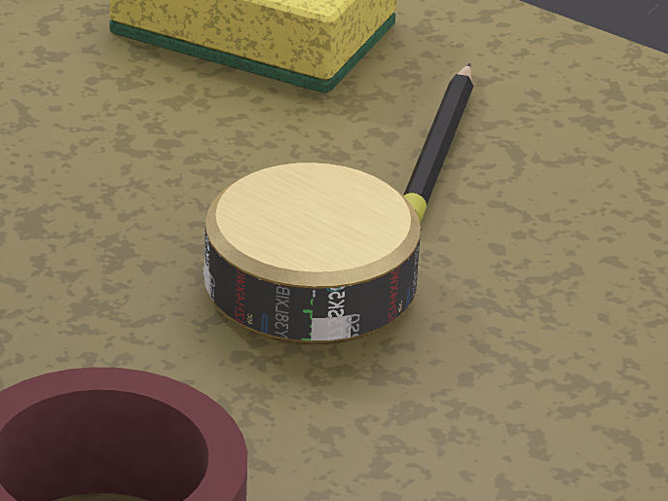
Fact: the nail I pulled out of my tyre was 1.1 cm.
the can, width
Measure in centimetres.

8 cm

